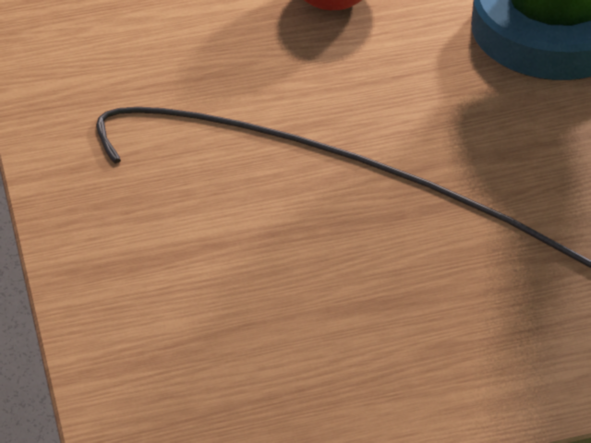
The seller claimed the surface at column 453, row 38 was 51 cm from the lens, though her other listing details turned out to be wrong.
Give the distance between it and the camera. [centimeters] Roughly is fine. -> 129
